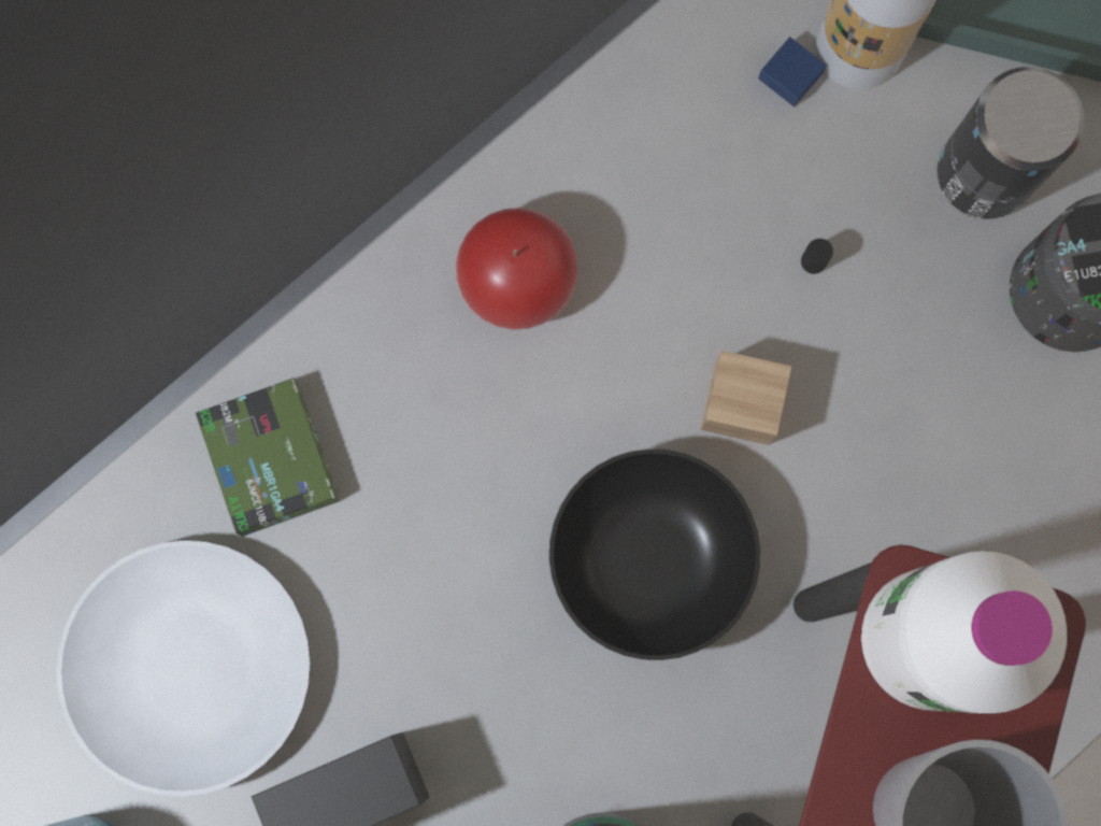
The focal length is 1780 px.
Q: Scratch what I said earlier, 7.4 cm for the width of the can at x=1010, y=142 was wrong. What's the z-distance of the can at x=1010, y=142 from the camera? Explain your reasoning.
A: Physical size ~ 6.4 cm
Edge pixels: (972, 107), (1046, 179)
Size in pixels = sqrt((1046 - 972)**2 + (179 - 107)**2) = 103 px
Depth = focal length * physical size / size in pixels = 1780 * 6.4 / 103 = 110.6 cm
